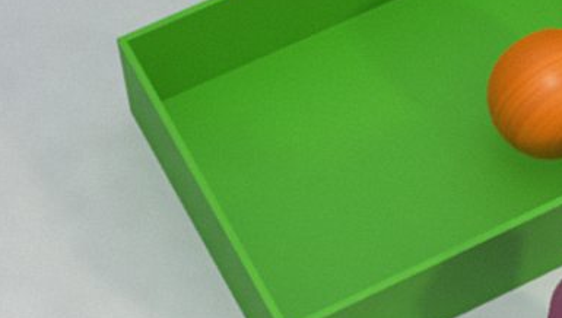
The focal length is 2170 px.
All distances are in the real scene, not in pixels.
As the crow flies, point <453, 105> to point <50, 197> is 23.1 cm.
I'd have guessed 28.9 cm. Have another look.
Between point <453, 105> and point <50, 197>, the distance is 23.1 cm.
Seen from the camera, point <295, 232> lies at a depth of 119 cm.
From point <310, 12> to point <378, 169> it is 10 cm.
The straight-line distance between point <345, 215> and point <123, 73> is 14.5 cm.
